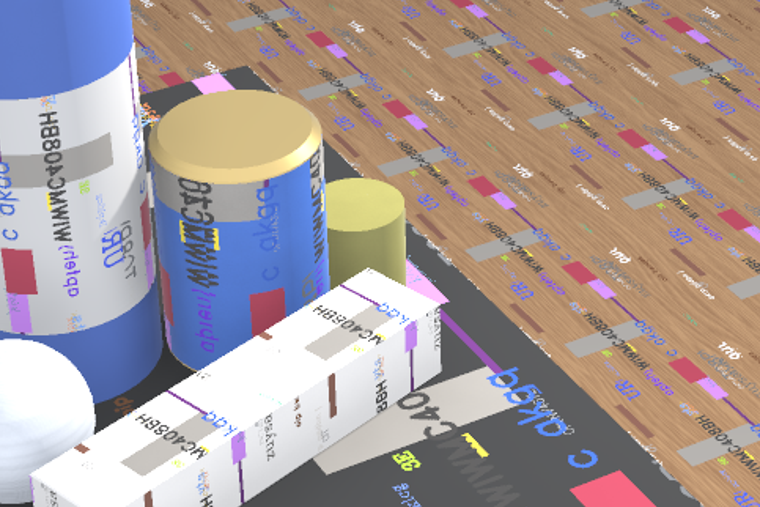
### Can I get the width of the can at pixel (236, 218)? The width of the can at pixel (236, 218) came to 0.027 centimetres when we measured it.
It looks closer to 7.2 centimetres, so I'd double-check that 0.027 centimetres.

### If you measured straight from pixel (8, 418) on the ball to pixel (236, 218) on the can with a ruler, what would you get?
About 12.9 centimetres

